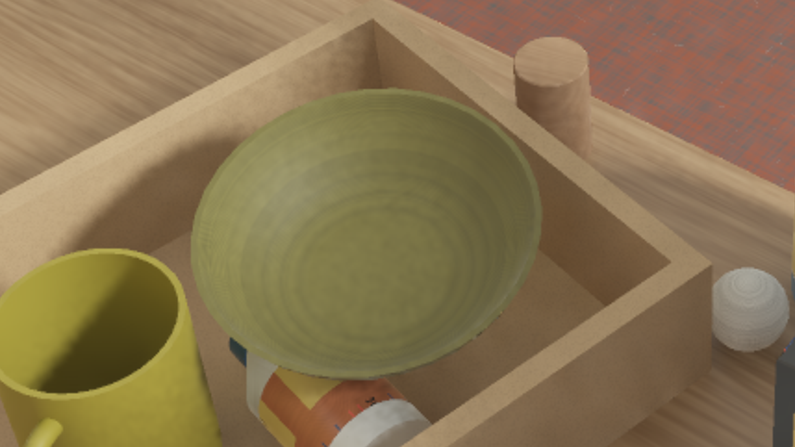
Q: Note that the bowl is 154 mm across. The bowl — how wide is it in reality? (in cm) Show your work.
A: True size ≈ 15.4 cm (your figure)
No estimate is needed, so the answer is 15.4 cm.
